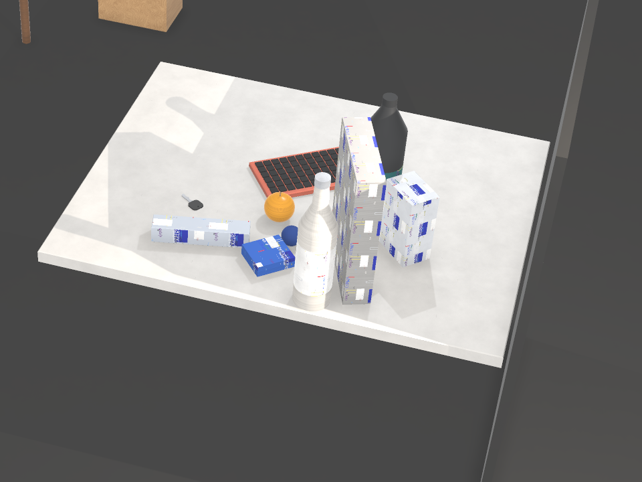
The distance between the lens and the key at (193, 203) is 295 centimeters.
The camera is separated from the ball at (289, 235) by 284 centimeters.
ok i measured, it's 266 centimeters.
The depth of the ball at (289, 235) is 266 centimeters.
